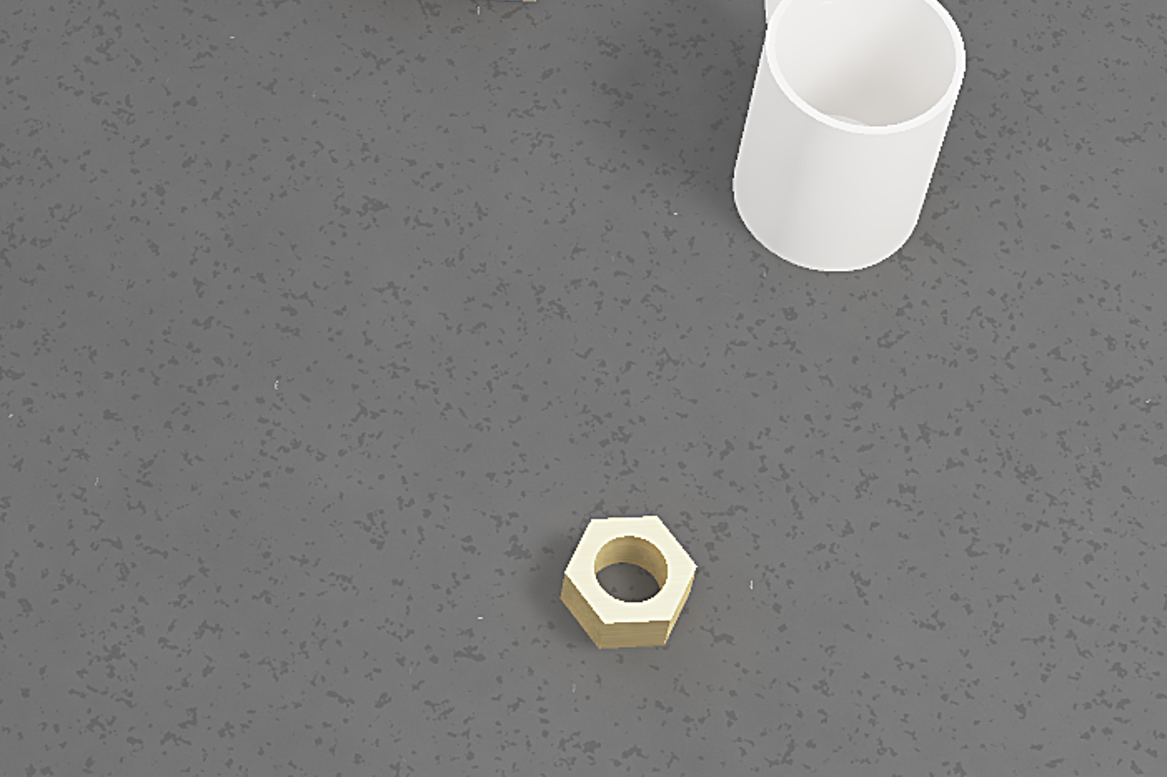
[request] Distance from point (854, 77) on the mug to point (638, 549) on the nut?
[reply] 0.2 metres
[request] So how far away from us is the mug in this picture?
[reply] 1.28 metres
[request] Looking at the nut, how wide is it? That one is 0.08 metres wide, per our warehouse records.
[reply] 0.08 metres
